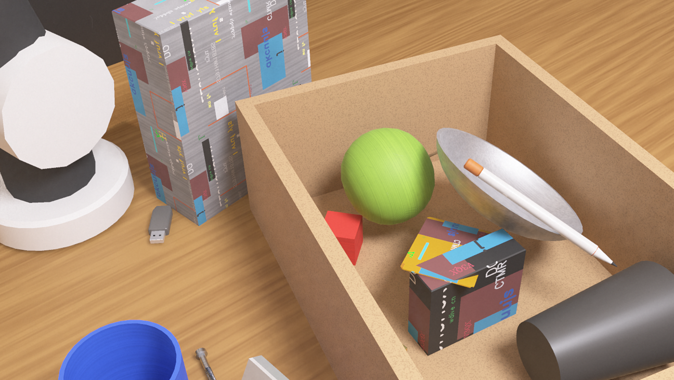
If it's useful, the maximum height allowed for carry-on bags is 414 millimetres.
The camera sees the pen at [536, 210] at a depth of 561 millimetres.
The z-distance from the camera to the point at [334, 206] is 723 millimetres.
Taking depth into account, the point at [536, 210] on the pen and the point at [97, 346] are 317 millimetres apart.
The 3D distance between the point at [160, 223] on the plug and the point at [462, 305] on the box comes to 293 millimetres.
